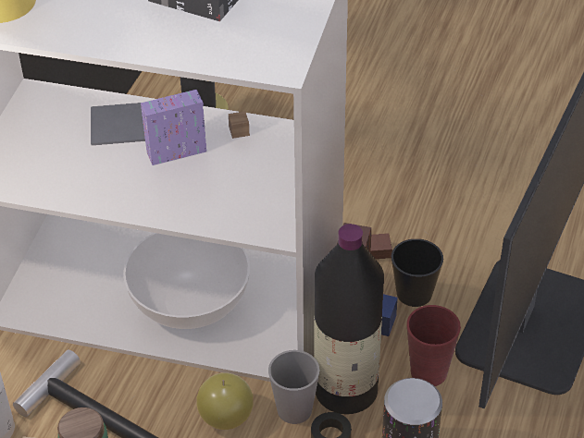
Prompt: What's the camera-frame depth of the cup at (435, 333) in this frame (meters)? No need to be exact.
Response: 1.8 meters

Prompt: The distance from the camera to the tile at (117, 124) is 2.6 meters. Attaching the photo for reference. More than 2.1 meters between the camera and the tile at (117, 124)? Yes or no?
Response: yes

